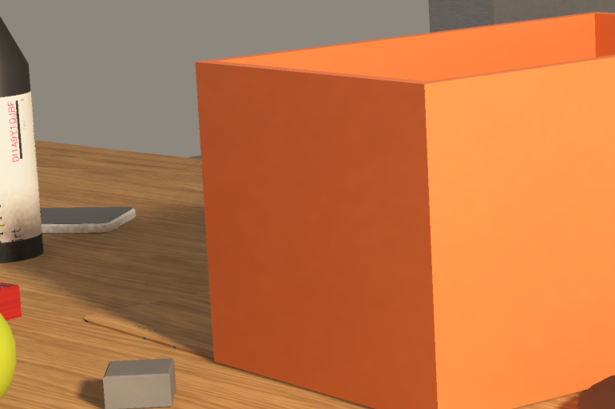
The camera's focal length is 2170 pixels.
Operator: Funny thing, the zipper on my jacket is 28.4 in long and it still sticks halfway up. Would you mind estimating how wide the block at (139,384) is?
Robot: ~1.5 in
